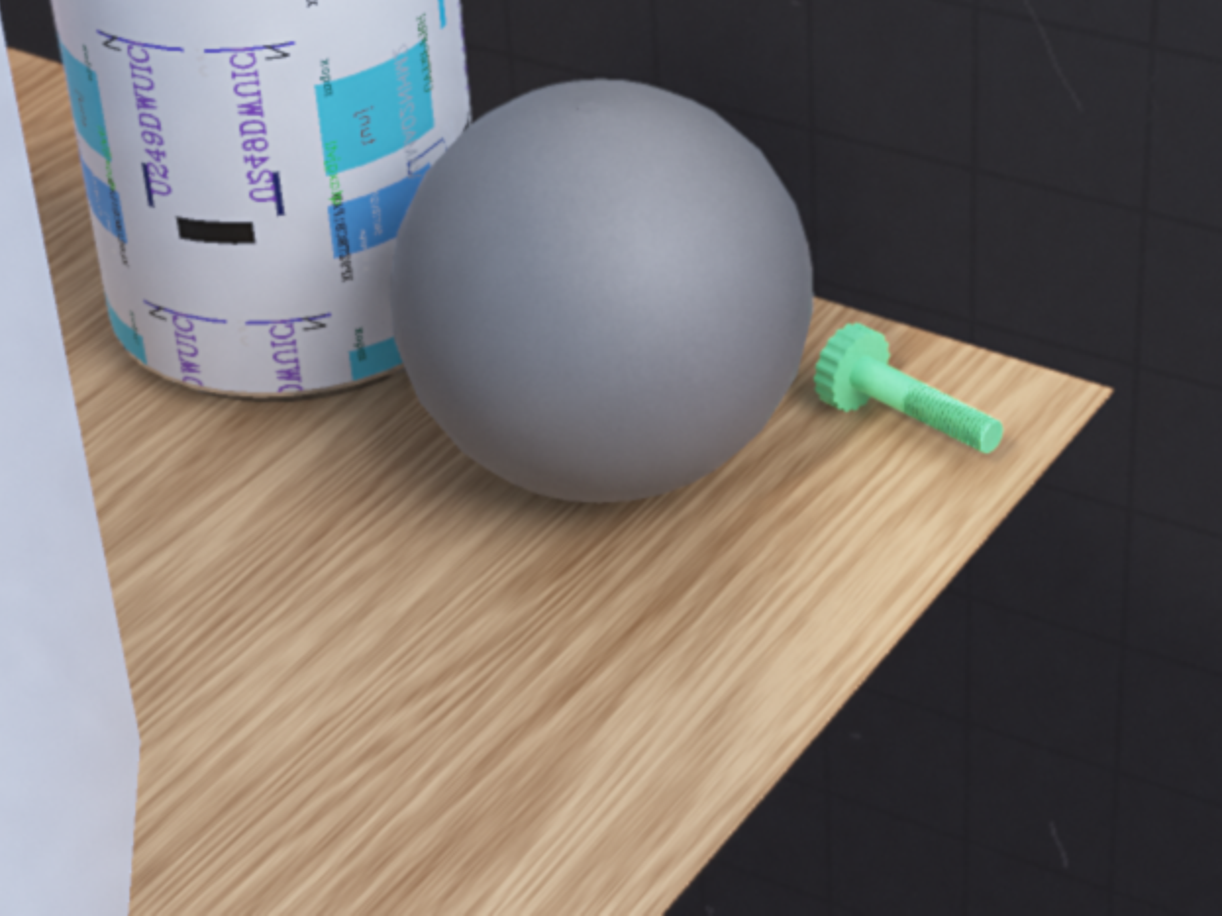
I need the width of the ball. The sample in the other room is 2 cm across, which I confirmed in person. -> 6 cm or so.
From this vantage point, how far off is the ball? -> Looks like 43 cm.
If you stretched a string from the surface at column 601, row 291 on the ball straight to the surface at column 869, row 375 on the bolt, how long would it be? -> About 7 cm apart.
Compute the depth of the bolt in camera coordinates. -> That's 49 cm.
